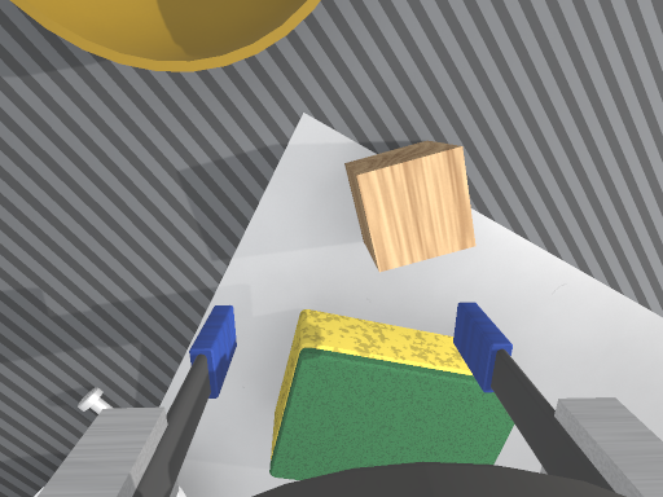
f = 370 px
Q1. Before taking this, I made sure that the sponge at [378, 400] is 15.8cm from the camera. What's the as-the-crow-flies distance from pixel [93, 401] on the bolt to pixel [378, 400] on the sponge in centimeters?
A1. Approx. 14 cm

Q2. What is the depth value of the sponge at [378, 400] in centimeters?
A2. 15.8 cm

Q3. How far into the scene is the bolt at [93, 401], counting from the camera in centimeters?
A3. Approx. 18.3 cm

